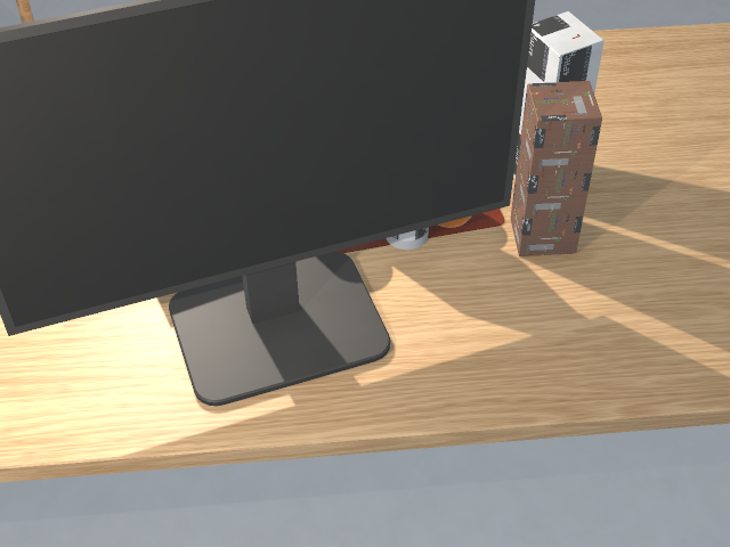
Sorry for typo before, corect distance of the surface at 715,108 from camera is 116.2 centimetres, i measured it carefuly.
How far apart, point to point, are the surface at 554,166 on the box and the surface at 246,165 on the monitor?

approximately 28.3 centimetres

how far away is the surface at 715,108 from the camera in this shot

116.2 centimetres

